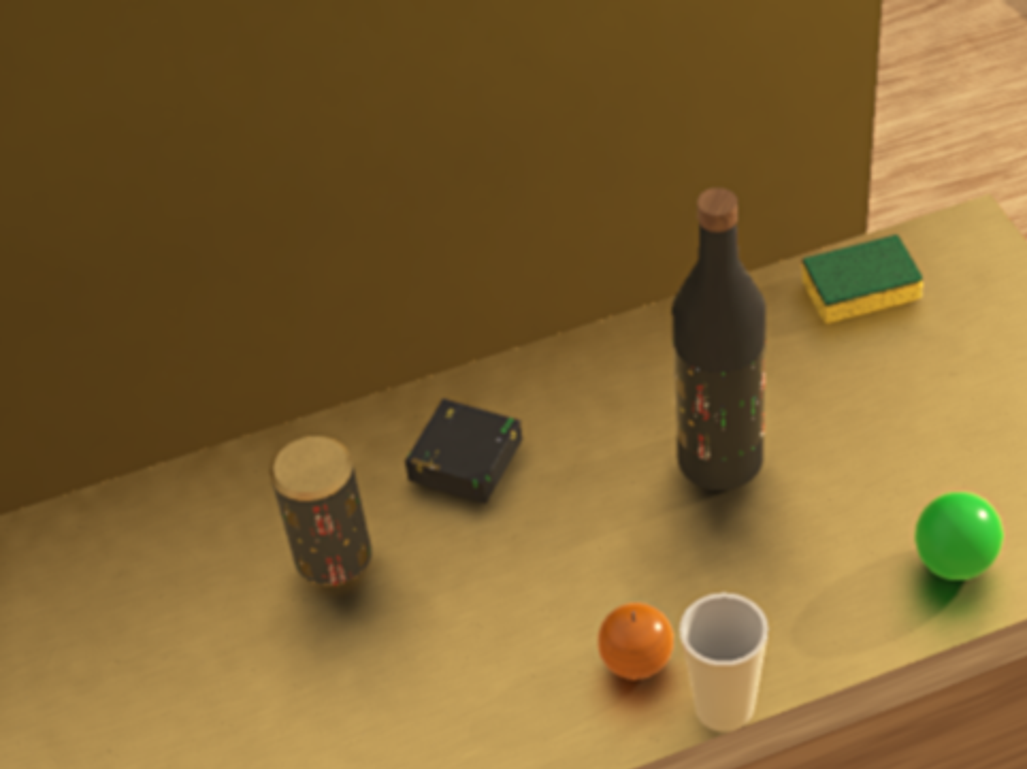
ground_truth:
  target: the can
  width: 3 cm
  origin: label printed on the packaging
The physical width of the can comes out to 3 cm.
